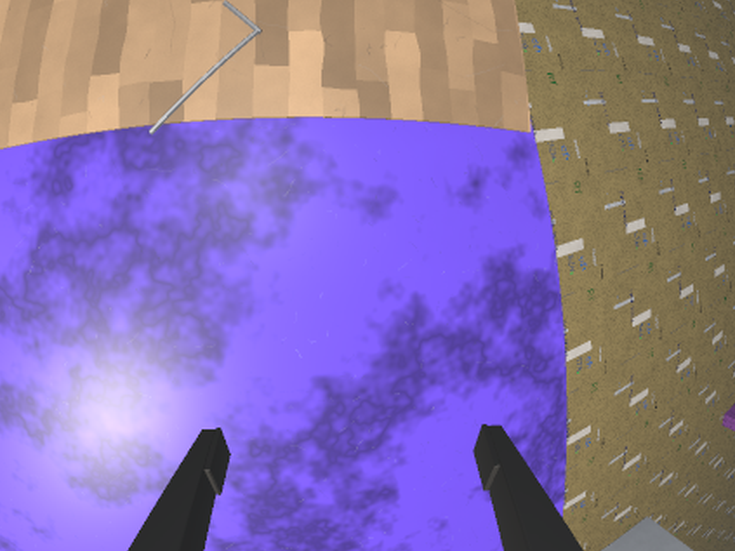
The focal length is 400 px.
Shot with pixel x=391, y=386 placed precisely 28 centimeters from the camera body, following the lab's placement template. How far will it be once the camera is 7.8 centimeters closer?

That comes to 20.2 centimeters.

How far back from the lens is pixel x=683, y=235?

133.4 centimeters.

